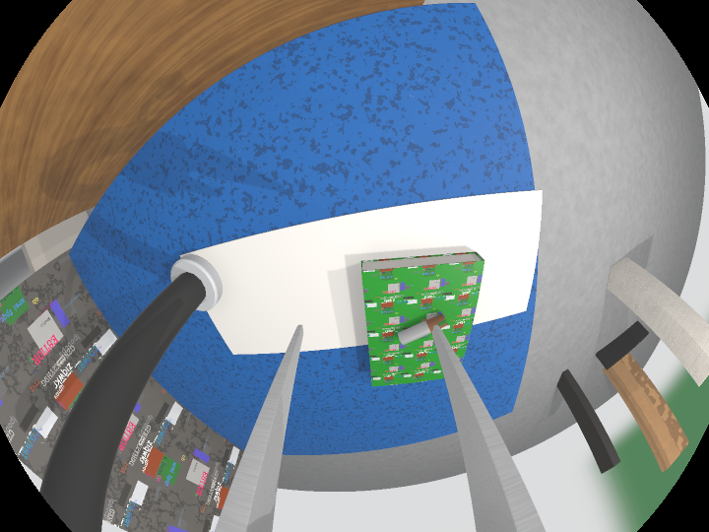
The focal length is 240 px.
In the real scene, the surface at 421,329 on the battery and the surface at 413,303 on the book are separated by 1.4in, point to point.
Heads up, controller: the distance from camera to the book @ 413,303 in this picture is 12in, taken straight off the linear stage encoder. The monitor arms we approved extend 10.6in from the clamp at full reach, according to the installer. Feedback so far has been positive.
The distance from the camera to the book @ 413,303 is 12in.
